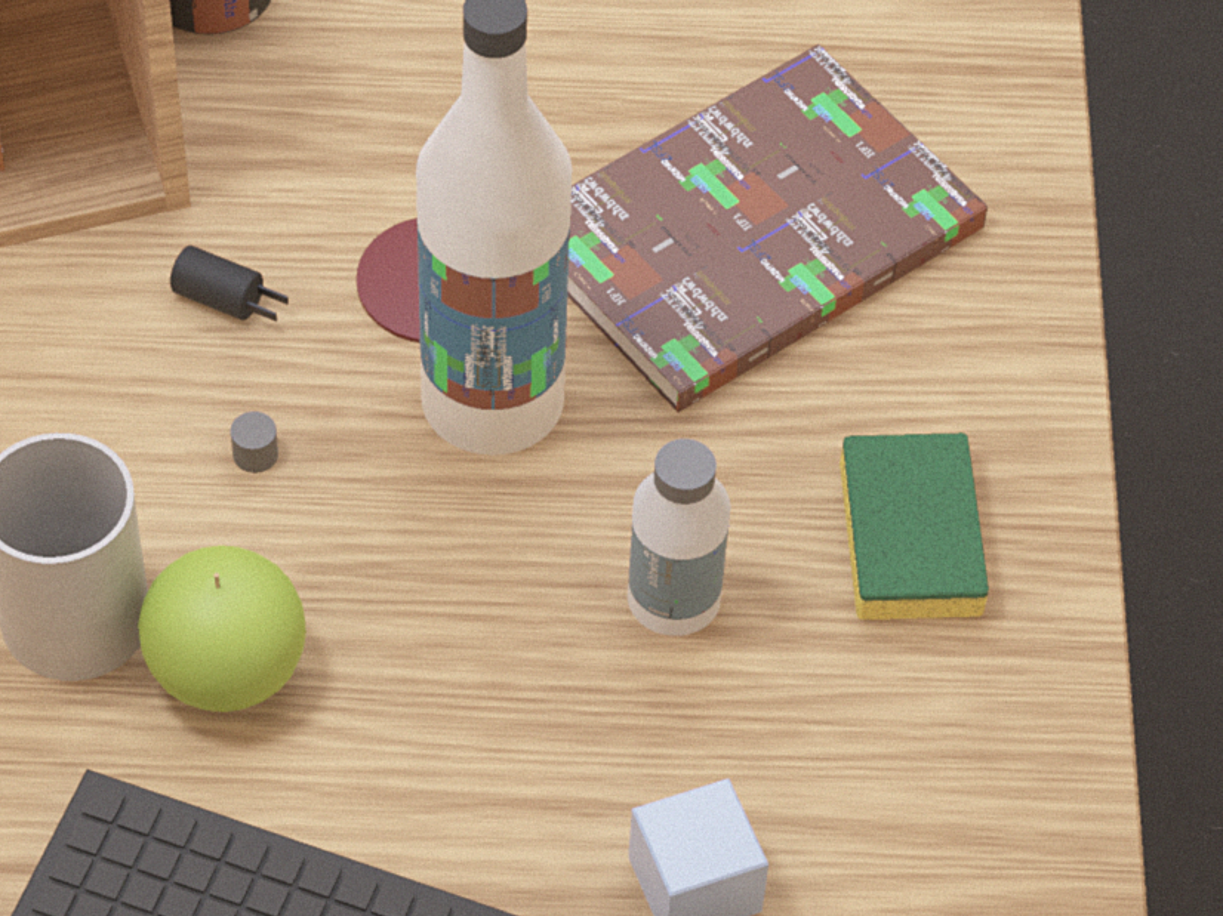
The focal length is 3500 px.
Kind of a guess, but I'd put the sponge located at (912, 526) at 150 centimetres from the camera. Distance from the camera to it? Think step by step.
True size ≈ 6.9 cm
Edges: (847, 533), (979, 518)
Apparent size = √((979 - 847)² + (533 - 518)²) = 133 px
Distance = focal length · true size / apparent size = 3500 · 6.9 / 133 = 181.6 cm
